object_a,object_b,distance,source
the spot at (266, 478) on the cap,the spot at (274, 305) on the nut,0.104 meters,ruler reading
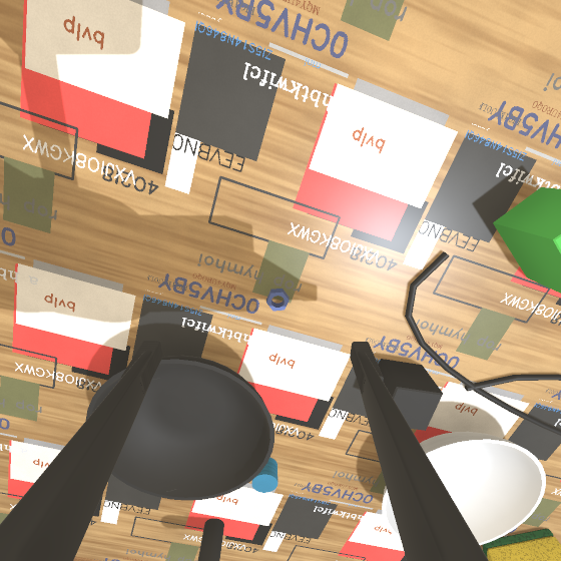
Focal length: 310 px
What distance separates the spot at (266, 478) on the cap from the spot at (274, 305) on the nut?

0.104 meters, going by the figure you gave.

